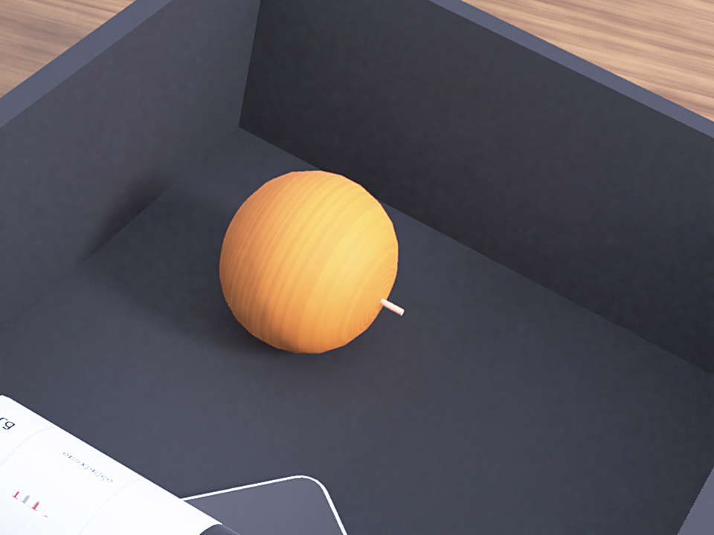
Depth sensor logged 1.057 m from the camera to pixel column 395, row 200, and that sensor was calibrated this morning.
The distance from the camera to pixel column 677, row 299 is 0.985 m.
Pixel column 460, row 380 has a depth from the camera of 0.96 m.
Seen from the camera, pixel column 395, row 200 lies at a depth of 1.057 m.
